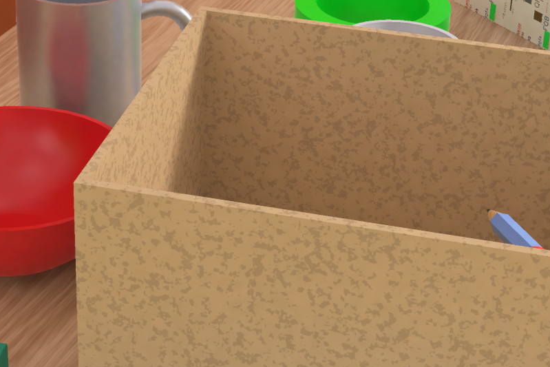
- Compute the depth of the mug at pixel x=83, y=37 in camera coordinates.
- The range from the camera to the mug at pixel x=83, y=37 is 0.86 metres.
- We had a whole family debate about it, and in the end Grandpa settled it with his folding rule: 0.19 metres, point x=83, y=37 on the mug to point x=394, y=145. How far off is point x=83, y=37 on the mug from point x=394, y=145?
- Between point x=83, y=37 on the mug and point x=394, y=145, the distance is 0.19 metres.
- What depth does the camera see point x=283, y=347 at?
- Point x=283, y=347 has a depth from the camera of 0.675 metres.
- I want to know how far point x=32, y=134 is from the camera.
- Seen from the camera, point x=32, y=134 lies at a depth of 0.877 metres.
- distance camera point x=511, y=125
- The distance from the camera to point x=511, y=125 is 0.818 metres.
